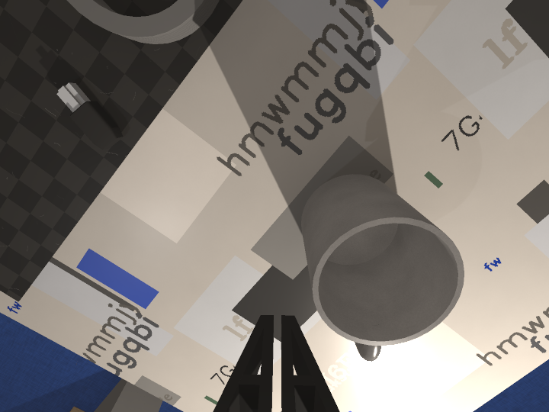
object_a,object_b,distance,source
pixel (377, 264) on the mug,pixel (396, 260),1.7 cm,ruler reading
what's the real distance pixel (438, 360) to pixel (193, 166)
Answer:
27.6 cm
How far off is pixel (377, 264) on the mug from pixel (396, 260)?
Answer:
1.7 cm
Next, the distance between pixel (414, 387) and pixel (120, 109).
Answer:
34.8 cm
